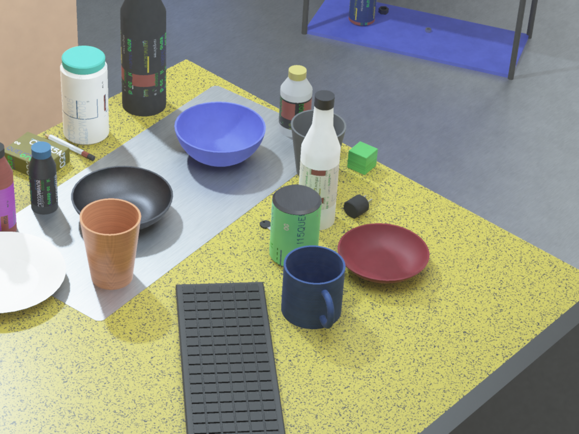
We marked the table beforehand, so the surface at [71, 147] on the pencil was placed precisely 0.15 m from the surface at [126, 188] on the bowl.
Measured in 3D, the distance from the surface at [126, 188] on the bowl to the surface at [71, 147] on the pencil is 0.15 m.
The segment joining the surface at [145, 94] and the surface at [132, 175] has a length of 0.21 m.
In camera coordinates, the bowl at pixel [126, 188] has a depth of 2.42 m.
